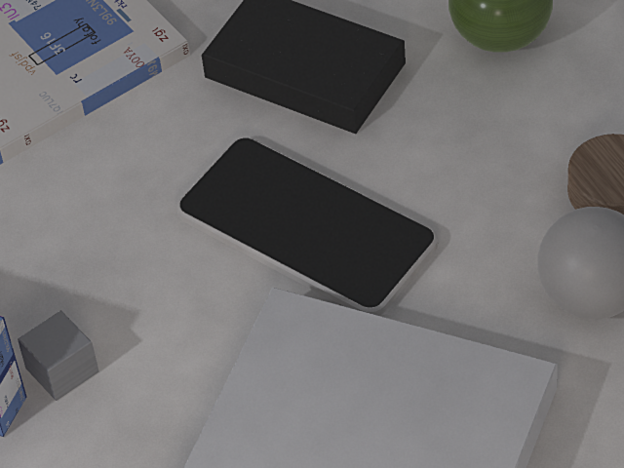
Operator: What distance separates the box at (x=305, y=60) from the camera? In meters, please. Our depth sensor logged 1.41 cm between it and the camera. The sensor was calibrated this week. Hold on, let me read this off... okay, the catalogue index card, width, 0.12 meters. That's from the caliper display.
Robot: About 1.41 meters, going by the photo. Is 1.41 cm a typo?
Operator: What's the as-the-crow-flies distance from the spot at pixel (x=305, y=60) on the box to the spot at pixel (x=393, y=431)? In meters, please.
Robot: 0.27 meters.
